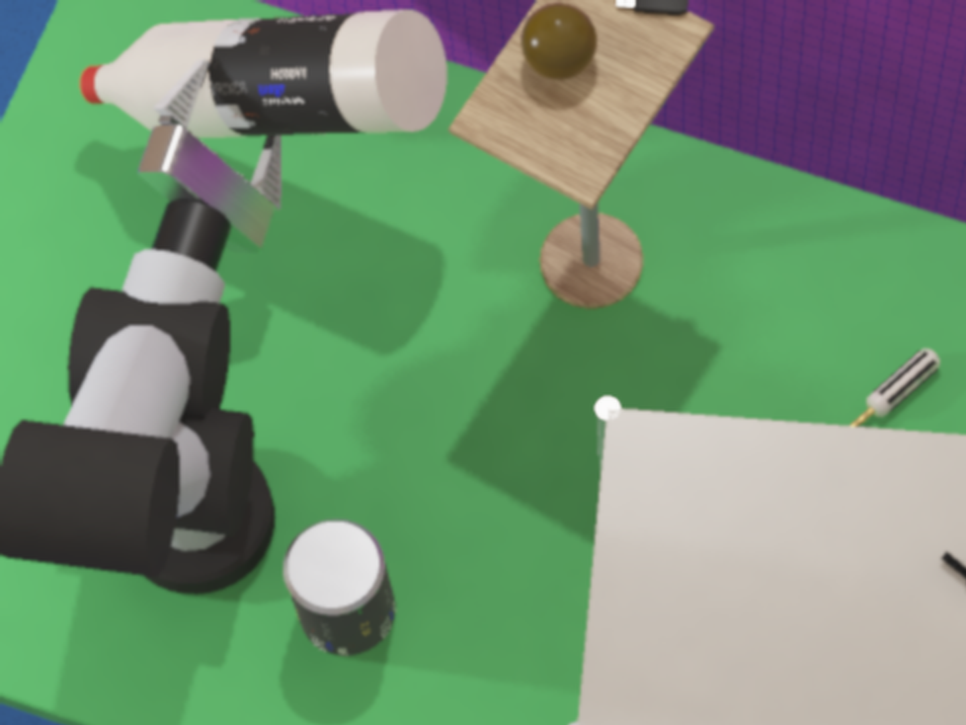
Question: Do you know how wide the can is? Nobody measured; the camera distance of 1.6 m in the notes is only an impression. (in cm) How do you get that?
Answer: Depth ≈ 222.9 cm
Edge pixels: (292, 603), (387, 572)
Size in pixels = √((387 − 292)² + (603 − 572)²) = 100 px
Focal length ≈ 3060 px
Real size = depth × size in pixels / focal length = 222.9 × 100 / 3060 = 7.3 cm
